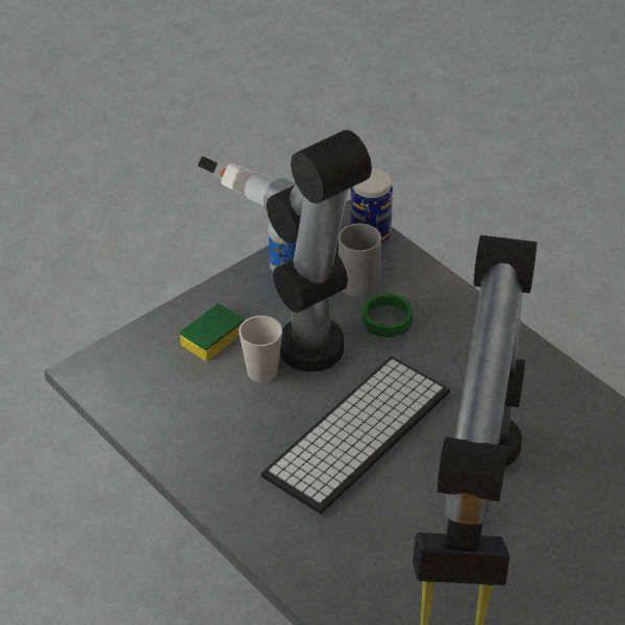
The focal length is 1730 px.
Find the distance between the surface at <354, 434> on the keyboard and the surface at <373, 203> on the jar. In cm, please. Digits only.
51
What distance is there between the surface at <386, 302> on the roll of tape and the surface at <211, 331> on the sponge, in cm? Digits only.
34
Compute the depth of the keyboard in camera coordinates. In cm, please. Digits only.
295
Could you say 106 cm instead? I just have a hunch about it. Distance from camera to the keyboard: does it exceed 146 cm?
yes
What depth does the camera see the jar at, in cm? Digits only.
325
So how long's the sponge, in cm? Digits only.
11
